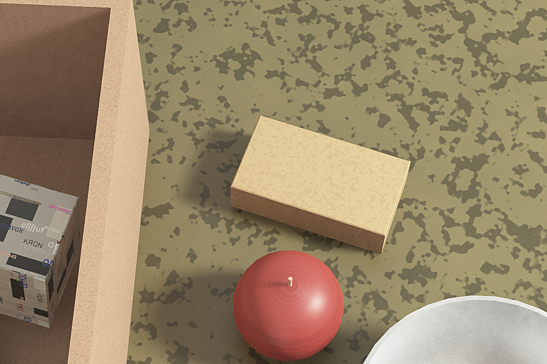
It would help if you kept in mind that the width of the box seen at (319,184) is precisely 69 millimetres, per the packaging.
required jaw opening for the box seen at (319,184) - 69 millimetres.
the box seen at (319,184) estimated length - 115 millimetres.
